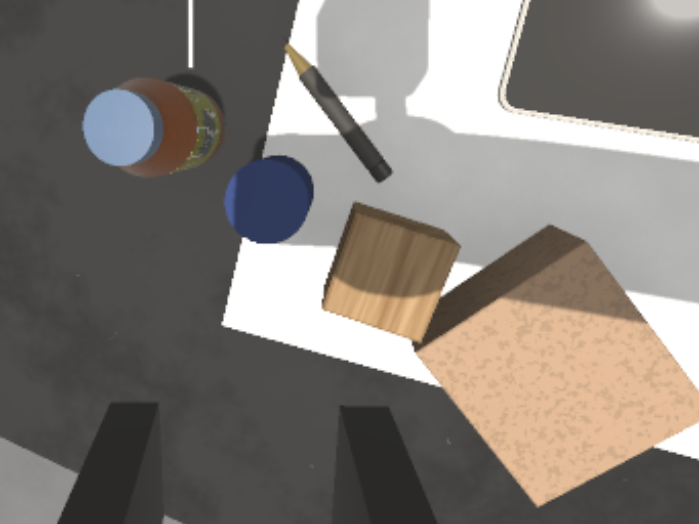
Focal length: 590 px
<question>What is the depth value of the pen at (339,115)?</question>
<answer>323 millimetres</answer>
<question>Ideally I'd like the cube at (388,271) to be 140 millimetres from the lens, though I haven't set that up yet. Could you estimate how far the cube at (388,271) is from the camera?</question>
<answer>299 millimetres</answer>
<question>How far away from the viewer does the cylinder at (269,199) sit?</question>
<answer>288 millimetres</answer>
